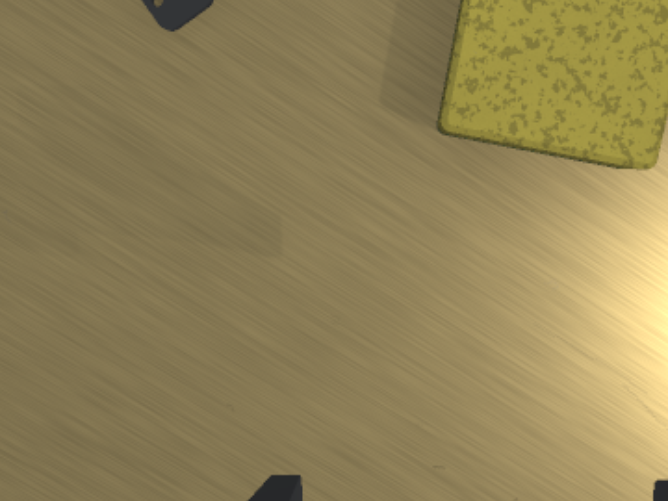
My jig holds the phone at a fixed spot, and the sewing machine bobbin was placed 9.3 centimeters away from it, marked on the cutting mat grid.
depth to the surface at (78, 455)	30.3 centimeters
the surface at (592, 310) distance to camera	27.9 centimeters
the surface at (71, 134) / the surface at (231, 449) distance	12.7 centimeters
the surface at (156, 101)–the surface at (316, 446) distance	13.7 centimeters
